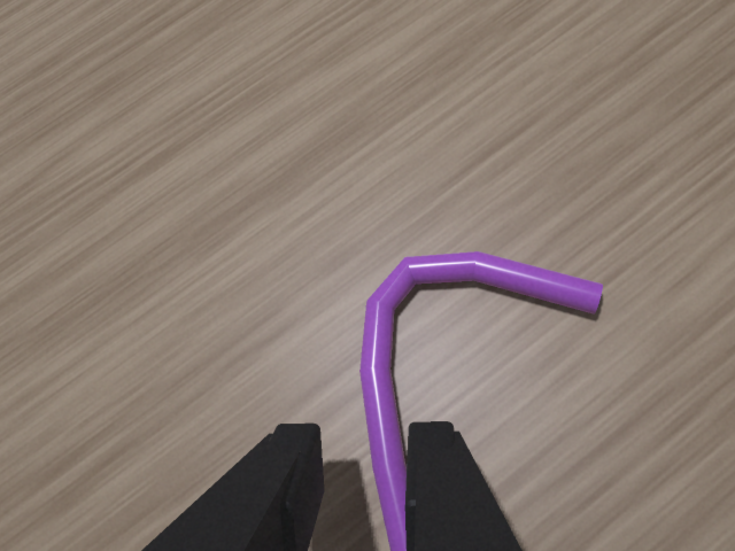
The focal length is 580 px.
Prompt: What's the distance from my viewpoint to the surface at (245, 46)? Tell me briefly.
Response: 6.1 in or so.

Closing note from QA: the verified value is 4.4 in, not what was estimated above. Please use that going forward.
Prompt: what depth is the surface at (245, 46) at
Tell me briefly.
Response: The camera is 4.4 in from the surface at (245, 46).

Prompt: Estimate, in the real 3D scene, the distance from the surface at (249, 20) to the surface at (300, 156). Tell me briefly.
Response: 1.4 in

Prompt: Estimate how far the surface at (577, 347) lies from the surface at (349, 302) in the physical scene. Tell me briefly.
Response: 1.3 in

